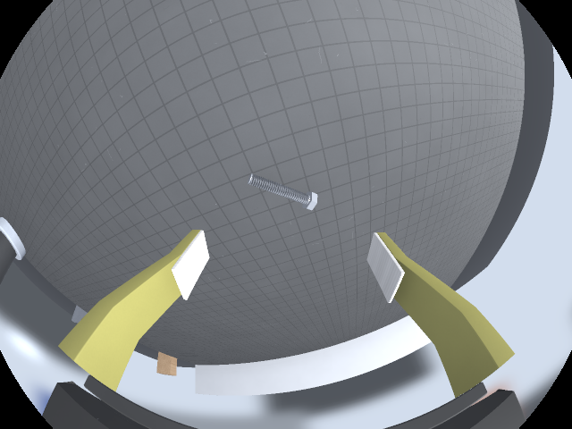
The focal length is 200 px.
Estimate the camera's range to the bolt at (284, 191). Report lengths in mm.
133

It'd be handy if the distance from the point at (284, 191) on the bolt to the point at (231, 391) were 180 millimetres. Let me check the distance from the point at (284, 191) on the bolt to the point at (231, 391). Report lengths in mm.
690

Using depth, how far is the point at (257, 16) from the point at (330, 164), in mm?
110

